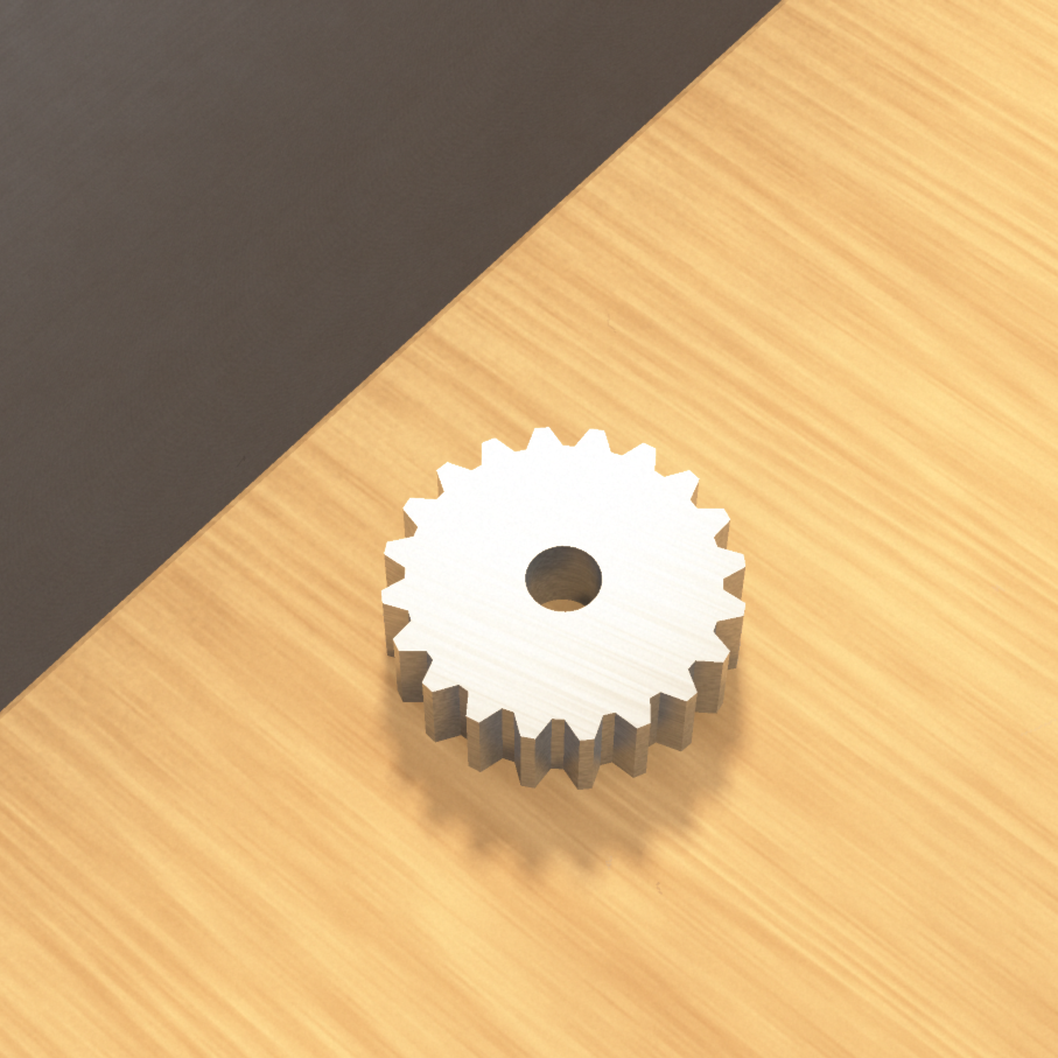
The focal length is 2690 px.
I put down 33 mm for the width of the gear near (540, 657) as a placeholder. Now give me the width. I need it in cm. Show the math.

Distance from the camera ≈ 40.2 cm
Endpoints: (382, 604), (743, 613)
Size in the image = √((743 - 382)² + (613 - 604)²) = 361 px
Actual size = distance from the camera · size in the image / focal length = 40.2 · 361 / 2690 = 5.4 cm
